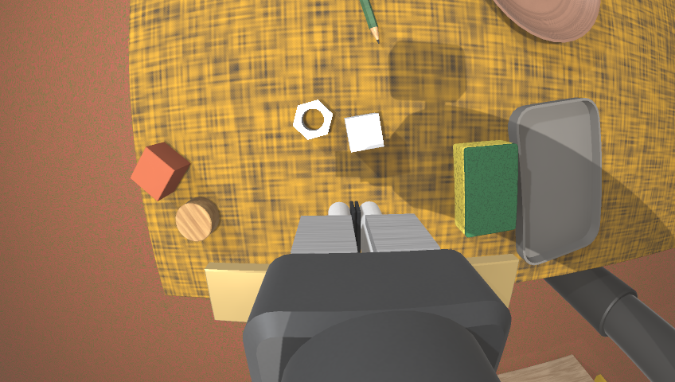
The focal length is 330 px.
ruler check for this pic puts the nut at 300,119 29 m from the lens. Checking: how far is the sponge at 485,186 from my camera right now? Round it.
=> 28 centimetres
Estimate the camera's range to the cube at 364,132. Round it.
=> 28 centimetres
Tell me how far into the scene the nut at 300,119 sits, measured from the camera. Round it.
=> 29 m can't be right. It looks like about 29 centimetres.
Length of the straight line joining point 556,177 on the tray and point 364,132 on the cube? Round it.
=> 23 centimetres
